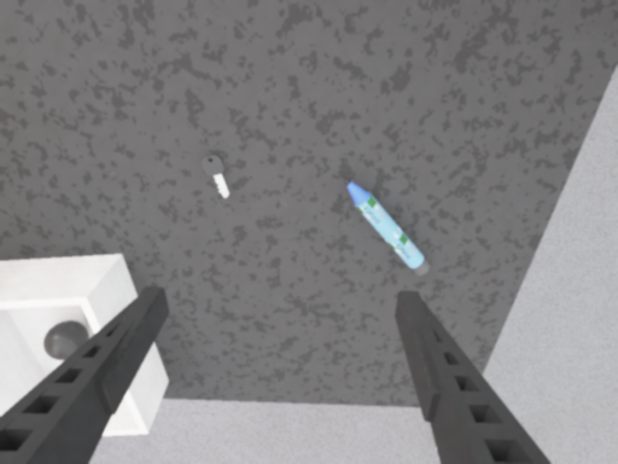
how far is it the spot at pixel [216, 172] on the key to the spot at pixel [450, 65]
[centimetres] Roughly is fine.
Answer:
Between the spot at pixel [216, 172] on the key and the spot at pixel [450, 65], the distance is 22 centimetres.
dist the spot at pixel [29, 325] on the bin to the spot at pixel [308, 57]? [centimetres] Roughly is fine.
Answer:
Going straight from the spot at pixel [29, 325] on the bin to the spot at pixel [308, 57] covers 43 centimetres.
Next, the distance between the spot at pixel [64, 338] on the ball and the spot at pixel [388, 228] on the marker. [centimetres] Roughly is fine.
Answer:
Straight-line distance, the spot at pixel [64, 338] on the ball to the spot at pixel [388, 228] on the marker: 36 centimetres.
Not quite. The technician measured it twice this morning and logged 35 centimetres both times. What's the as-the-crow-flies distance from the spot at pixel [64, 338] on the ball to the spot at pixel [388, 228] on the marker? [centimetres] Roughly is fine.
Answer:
From the spot at pixel [64, 338] on the ball to the spot at pixel [388, 228] on the marker it is 35 centimetres.
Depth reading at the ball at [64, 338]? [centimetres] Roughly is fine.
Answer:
The ball at [64, 338] sits 38 centimetres from the camera.
